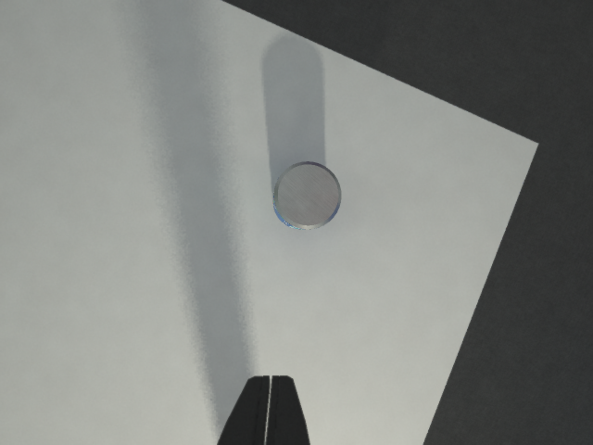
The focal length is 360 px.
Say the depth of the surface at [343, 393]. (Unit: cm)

Approximately 49.9 centimeters.

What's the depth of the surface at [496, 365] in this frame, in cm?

Approximately 137 centimeters.

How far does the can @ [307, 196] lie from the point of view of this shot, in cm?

Approximately 39 centimeters.

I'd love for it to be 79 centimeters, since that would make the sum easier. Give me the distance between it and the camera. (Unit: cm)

Approximately 39 centimeters.

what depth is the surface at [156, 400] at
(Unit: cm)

Approximately 48.1 centimeters.

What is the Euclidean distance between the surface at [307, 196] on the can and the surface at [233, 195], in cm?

Approximately 14.2 centimeters.

